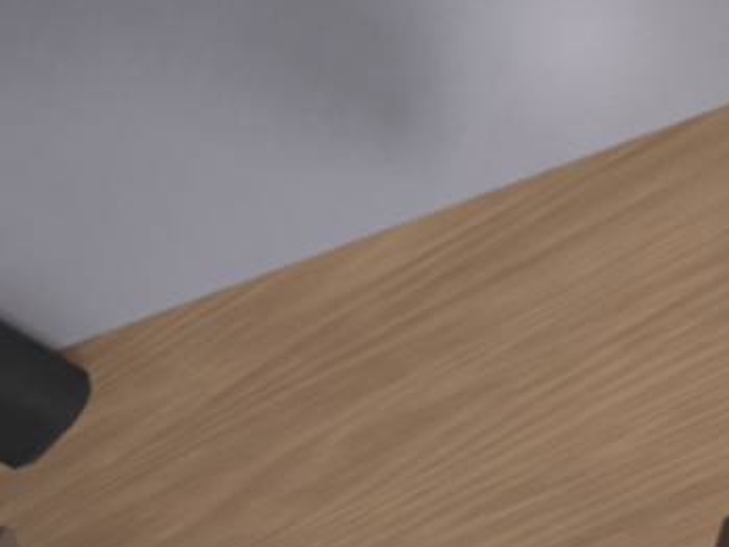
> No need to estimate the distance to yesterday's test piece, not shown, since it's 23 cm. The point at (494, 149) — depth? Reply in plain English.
The distance from the camera to the point at (494, 149) is 16.3 cm.
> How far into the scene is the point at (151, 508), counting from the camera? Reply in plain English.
Measured from the camera, the point at (151, 508) is 22.9 cm away.
